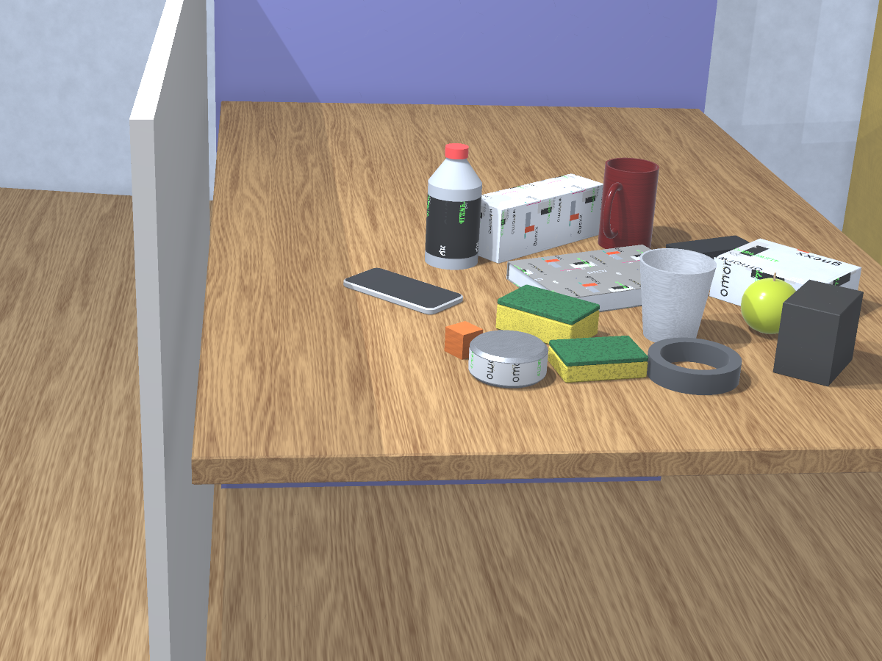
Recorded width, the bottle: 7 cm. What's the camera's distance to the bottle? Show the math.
Physical span = 7.0 cm (your figure)
Opposite edges: (427, 205), (480, 207)
Apparent span = √((480 − 427)² + (207 − 205)²) = 53 px
Focal length ≈ 1440 px
Distance = focal length × physical span / apparent span = 1440 × 7.0 / 53 = 190.2 cm
